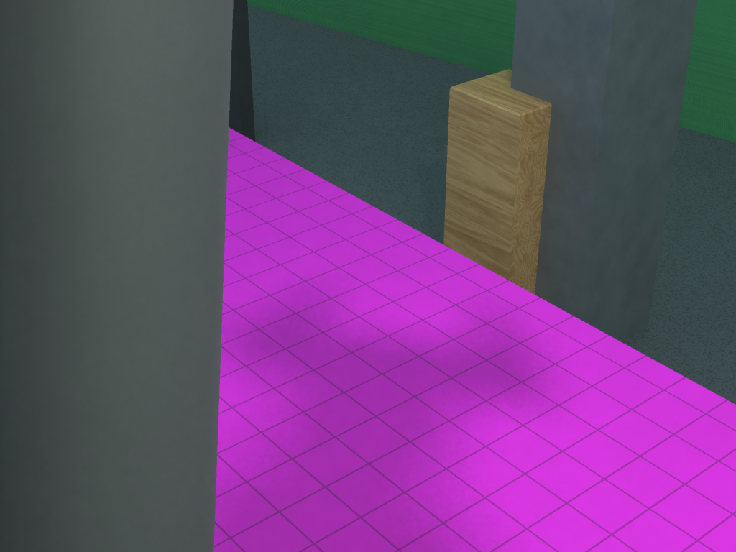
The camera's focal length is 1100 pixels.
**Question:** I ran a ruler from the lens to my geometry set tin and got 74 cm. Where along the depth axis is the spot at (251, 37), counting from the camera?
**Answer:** 435.9 cm

